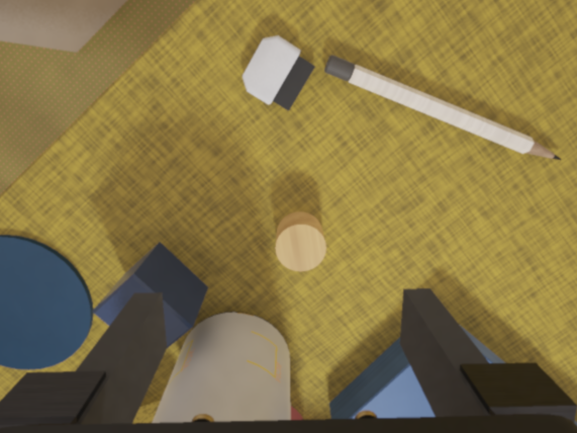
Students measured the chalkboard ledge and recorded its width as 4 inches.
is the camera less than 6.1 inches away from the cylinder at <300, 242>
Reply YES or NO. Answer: NO
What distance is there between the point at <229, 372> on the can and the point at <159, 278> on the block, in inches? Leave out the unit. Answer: 2.5
